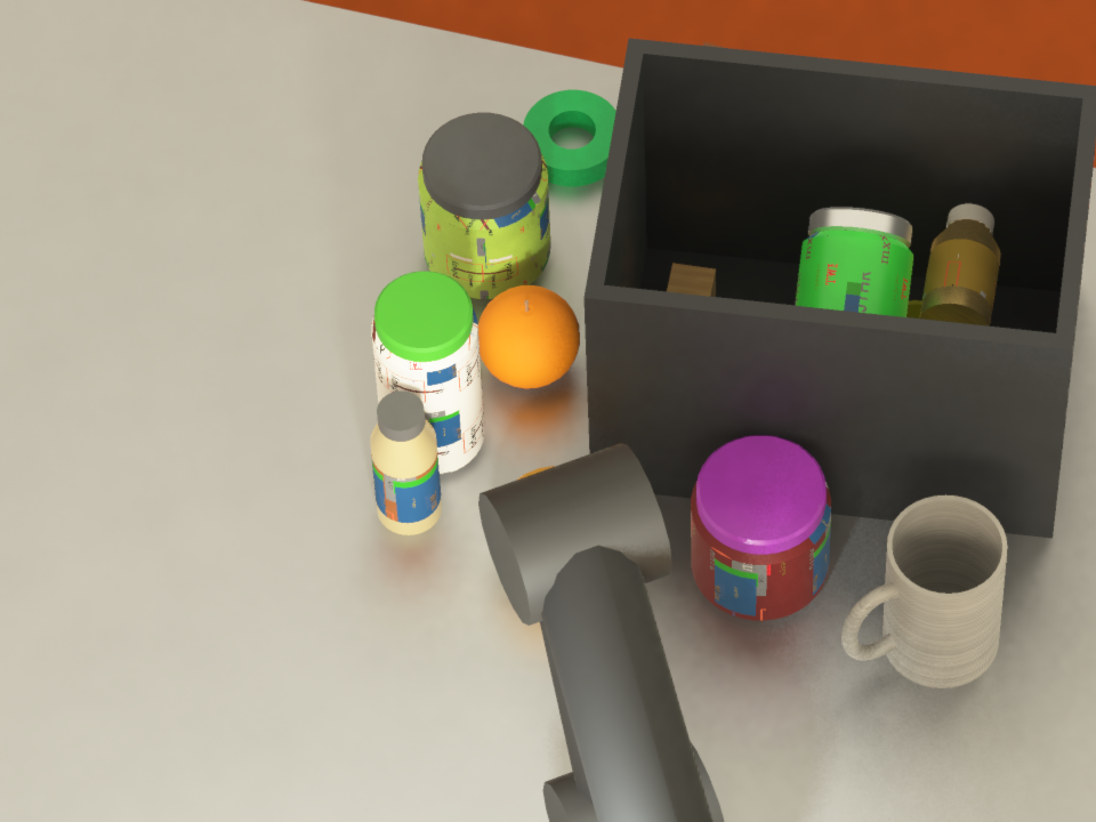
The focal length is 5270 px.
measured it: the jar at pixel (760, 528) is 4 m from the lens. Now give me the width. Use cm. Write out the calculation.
Depth ≈ 400.0 cm (from the question)
Edge pixels: (691, 528), (830, 528)
Apparent size = 830 − 691 = 139 px
Physical size = depth × apparent size / focal length = 400.0 × 139 / 5270 = 10.6 cm
